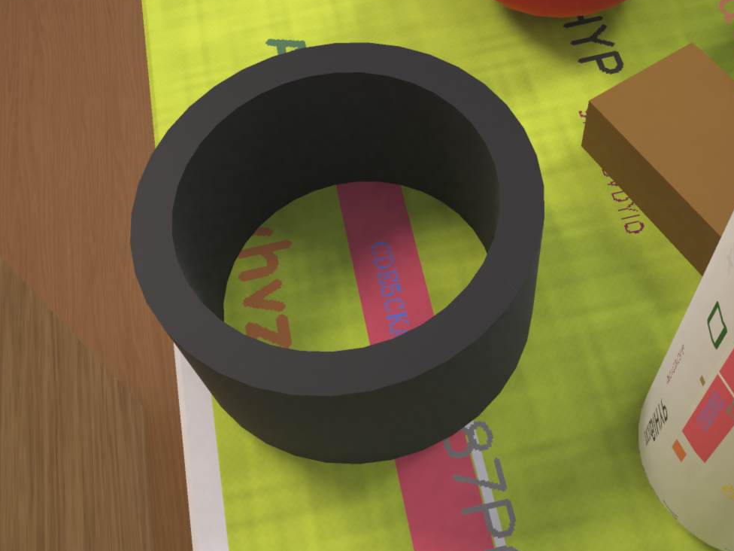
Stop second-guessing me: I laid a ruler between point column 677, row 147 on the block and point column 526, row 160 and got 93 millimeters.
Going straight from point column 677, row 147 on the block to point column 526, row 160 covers 93 millimeters.
